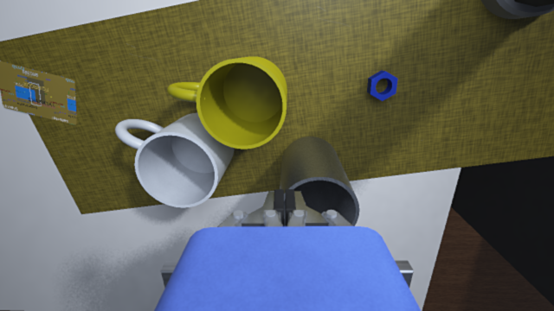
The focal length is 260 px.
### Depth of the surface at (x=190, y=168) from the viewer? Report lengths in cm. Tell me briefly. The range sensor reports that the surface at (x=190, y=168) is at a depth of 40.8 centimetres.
It's 40.8 centimetres, as stated.

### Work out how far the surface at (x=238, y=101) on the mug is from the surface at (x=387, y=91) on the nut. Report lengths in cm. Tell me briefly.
20.3 centimetres

